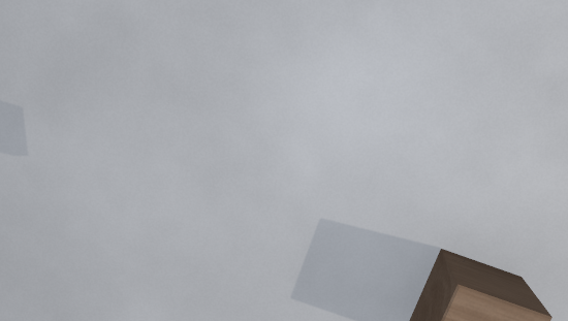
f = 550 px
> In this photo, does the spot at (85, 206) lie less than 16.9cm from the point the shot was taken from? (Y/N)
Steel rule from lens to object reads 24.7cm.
N
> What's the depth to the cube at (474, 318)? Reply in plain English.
In camera coordinates, the cube at (474, 318) has a depth of 19.8cm.
